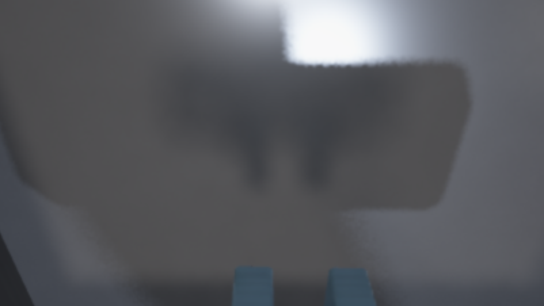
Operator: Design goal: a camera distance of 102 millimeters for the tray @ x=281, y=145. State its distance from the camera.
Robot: Estimated at 123 millimeters.
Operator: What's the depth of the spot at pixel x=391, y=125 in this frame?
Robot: Its depth is about 120 millimeters.
